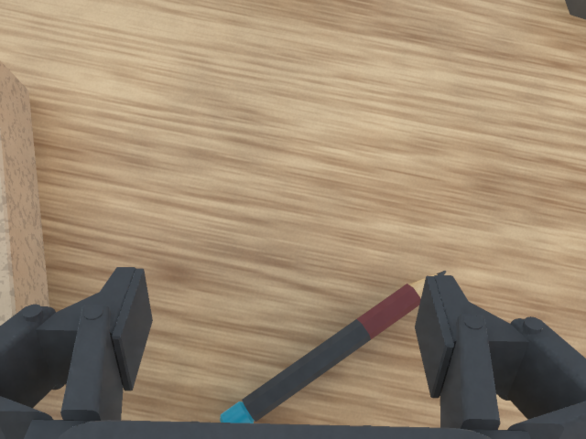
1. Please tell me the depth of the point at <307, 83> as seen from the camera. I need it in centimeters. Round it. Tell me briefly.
Around 21 cm.
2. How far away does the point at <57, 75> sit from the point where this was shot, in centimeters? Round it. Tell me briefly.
About 21 cm from the camera.
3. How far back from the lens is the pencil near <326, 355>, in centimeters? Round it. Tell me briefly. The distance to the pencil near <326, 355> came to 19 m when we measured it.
19 m can't be right. It looks like about 19 cm.
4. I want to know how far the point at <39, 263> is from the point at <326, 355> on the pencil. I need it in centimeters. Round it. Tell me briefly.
Estimated: 10 cm.
